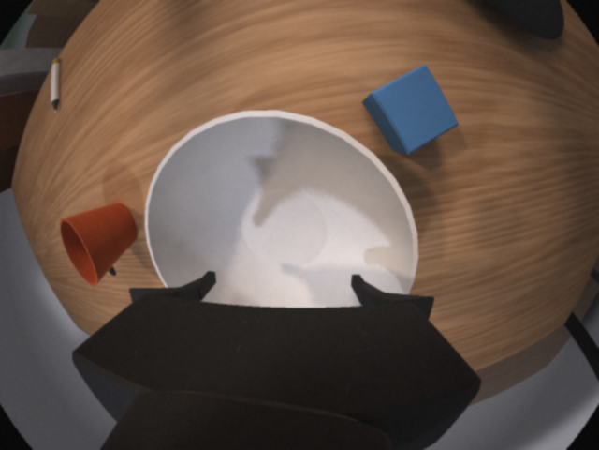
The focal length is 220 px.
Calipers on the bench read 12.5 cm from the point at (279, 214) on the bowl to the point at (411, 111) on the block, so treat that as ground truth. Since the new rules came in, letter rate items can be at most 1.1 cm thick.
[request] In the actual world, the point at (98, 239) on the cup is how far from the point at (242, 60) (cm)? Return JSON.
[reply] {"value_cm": 21.5}
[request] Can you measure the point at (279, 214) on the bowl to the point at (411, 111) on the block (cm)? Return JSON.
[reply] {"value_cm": 12.5}
